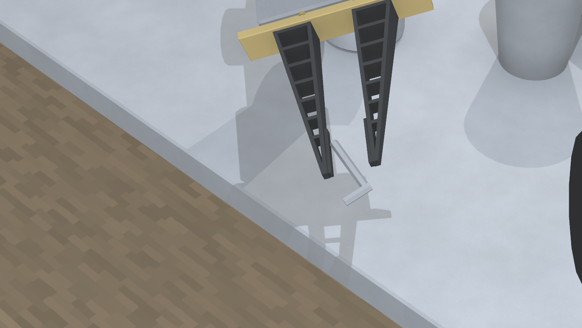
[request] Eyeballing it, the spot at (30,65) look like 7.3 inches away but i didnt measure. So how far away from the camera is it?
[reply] Roughly 89.2 inches.
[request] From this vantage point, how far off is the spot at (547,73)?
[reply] Roughly 44.1 inches.
